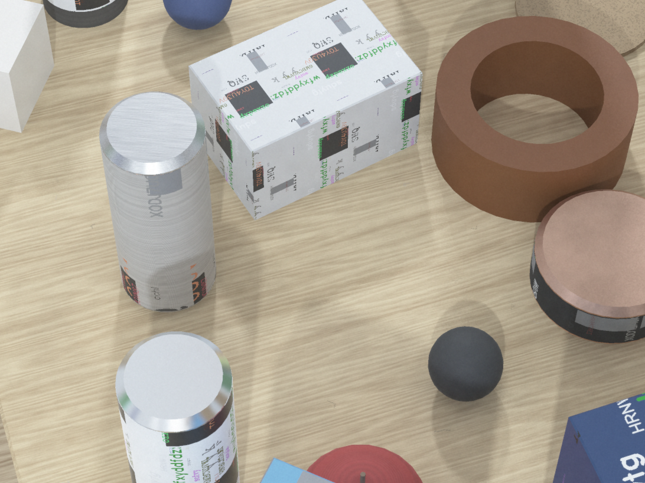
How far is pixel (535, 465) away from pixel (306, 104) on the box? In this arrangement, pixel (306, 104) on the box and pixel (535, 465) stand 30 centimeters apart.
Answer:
30 centimeters
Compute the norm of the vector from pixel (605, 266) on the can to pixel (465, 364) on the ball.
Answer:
Around 12.9 centimeters
